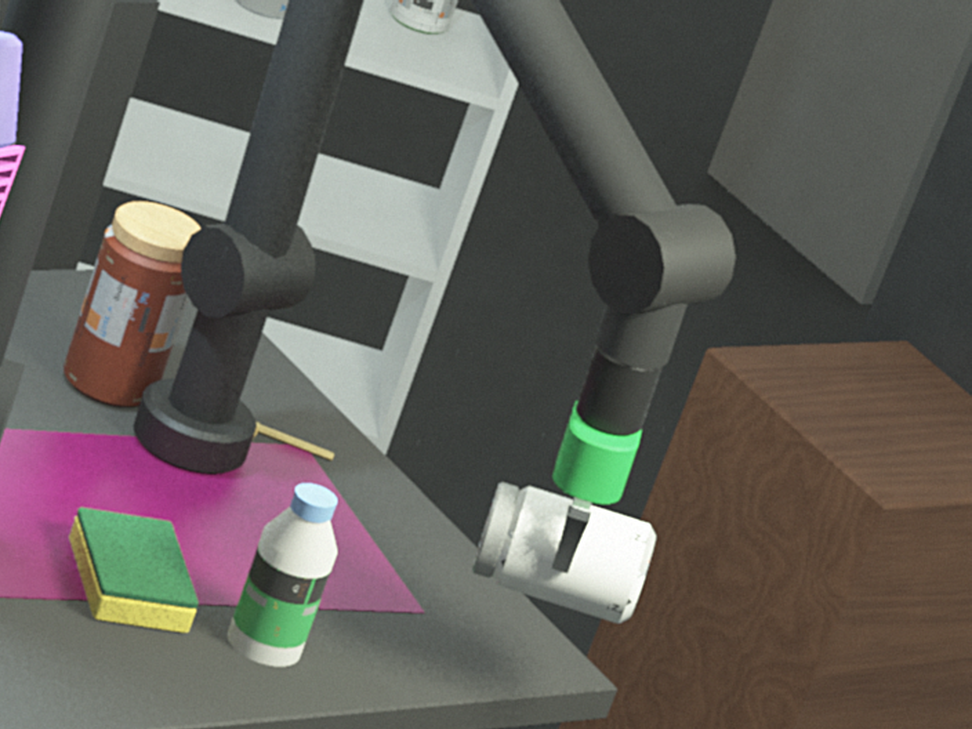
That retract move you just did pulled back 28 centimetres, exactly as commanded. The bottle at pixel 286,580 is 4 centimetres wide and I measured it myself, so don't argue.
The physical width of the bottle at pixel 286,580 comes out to 4 centimetres.
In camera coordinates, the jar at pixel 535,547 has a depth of 247 centimetres.
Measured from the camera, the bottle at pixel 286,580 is 248 centimetres away.
